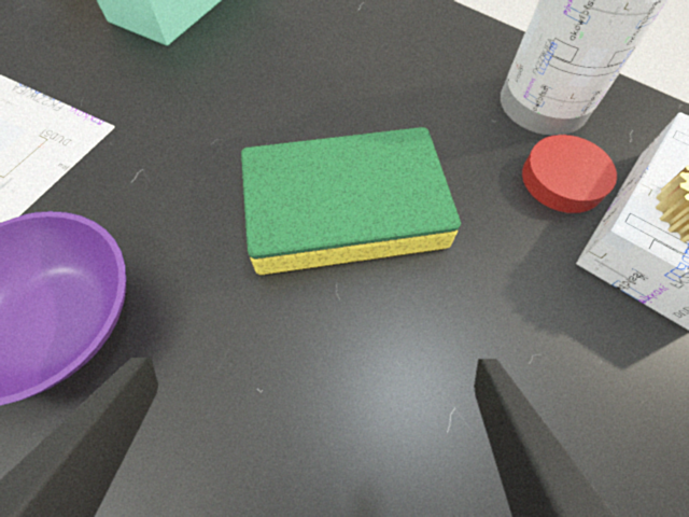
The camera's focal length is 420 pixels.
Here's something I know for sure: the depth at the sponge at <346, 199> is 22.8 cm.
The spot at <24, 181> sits 26.2 cm from the camera.
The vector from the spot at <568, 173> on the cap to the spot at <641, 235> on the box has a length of 6.3 cm.
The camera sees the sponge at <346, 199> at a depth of 22.8 cm.
